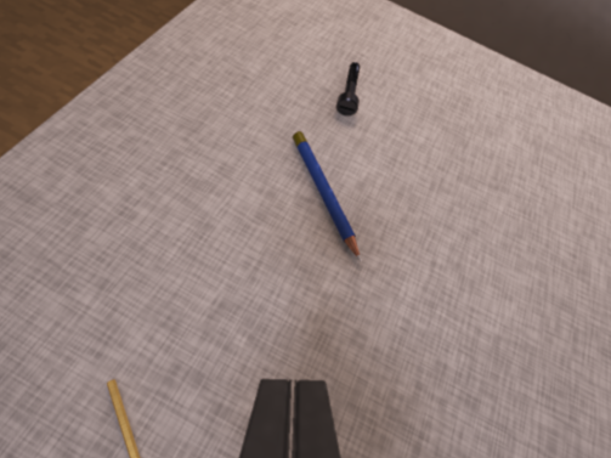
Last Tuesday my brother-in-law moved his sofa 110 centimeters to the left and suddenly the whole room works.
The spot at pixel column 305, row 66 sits 40.6 centimeters from the camera.
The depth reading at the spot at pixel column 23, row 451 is 21.1 centimeters.
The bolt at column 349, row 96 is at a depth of 36.3 centimeters.
